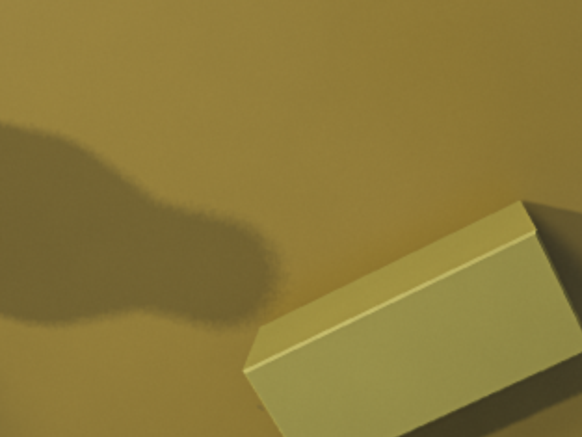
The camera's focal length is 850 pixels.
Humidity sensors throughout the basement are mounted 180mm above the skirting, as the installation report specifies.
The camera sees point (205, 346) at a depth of 260mm.
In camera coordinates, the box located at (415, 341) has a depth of 218mm.
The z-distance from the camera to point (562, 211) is 236mm.
